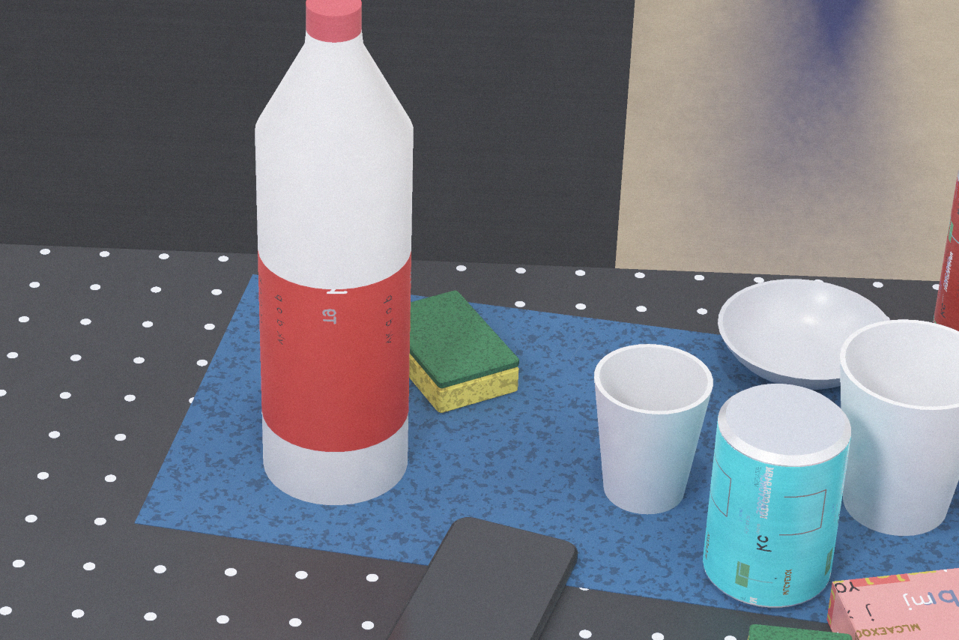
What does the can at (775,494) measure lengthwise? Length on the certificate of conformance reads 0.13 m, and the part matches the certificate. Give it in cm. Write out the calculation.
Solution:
True span ~ 13.0 cm (as stated)
Answer: 13.0 cm
